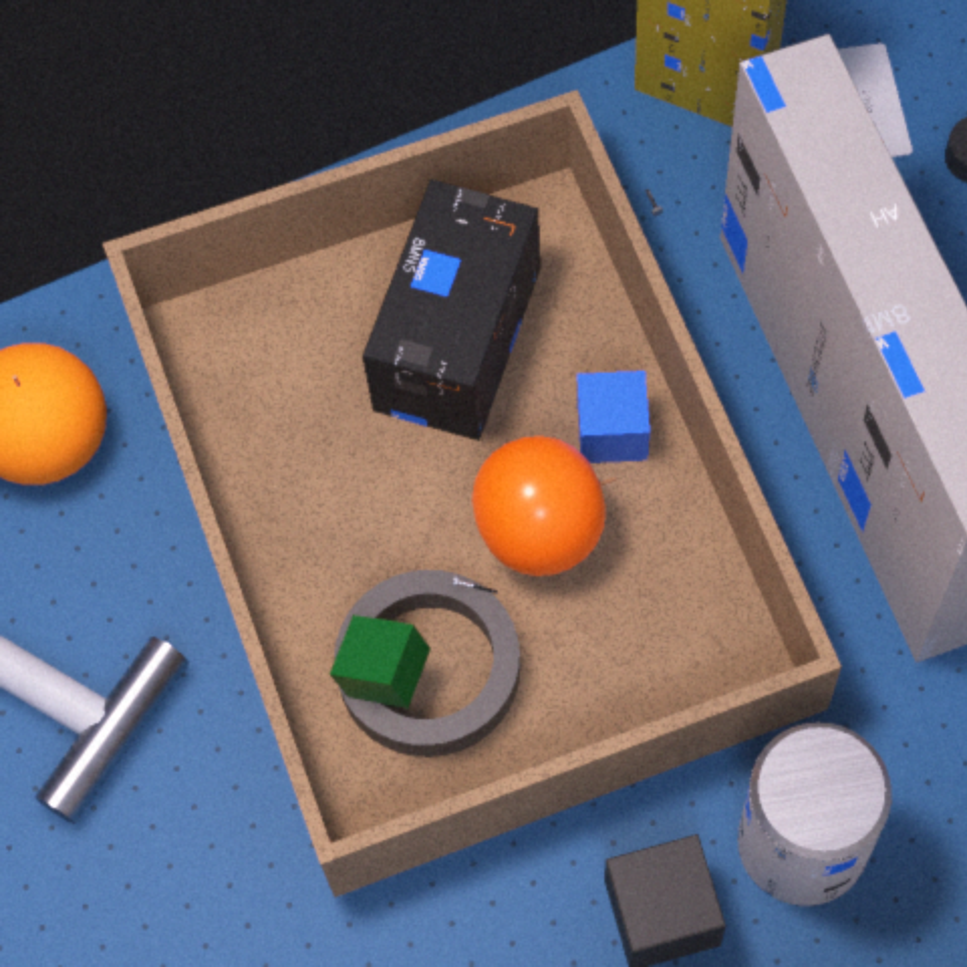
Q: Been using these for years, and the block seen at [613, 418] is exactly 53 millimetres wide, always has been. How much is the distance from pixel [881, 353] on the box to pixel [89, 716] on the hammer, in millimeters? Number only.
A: 639
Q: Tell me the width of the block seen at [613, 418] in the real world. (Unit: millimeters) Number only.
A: 53
